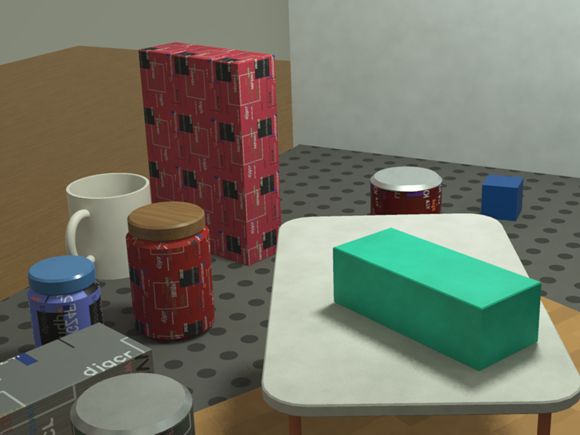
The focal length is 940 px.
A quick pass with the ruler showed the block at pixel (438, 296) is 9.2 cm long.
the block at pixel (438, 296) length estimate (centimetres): 9.2
